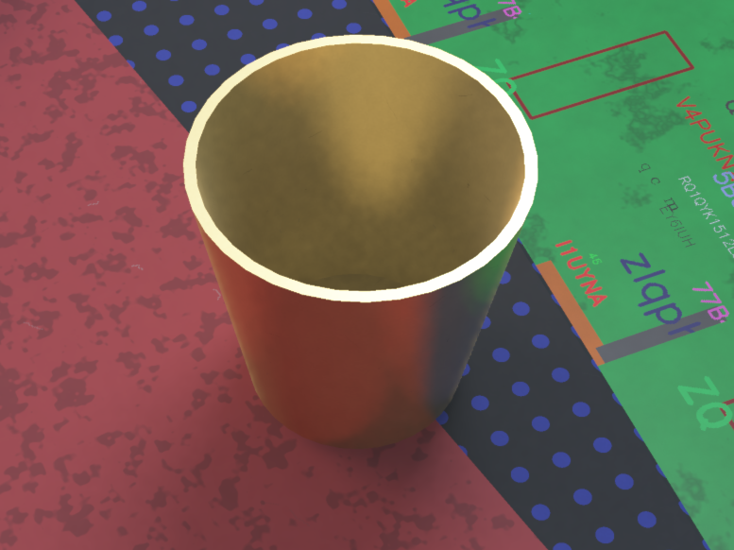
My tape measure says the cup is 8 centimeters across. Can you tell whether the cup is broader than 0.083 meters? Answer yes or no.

No.

